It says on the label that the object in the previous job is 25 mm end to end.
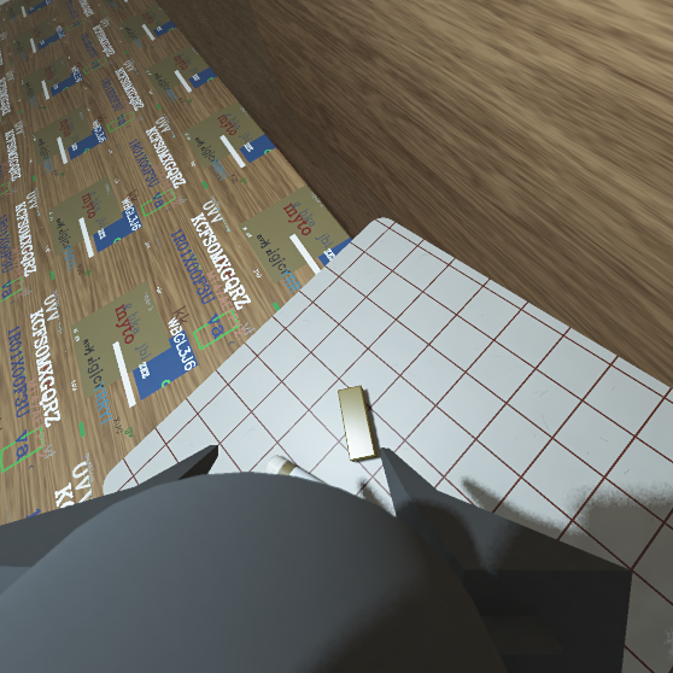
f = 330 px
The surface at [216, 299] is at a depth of 389 mm.
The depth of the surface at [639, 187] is 425 mm.
